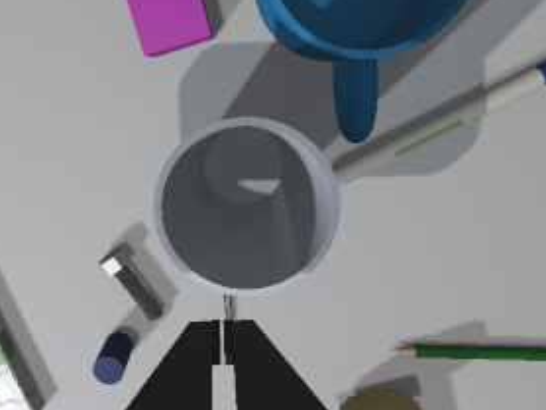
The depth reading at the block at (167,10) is 0.231 m.
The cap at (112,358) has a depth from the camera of 0.279 m.
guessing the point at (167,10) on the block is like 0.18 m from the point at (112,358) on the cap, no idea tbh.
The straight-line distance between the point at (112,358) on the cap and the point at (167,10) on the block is 0.187 m.
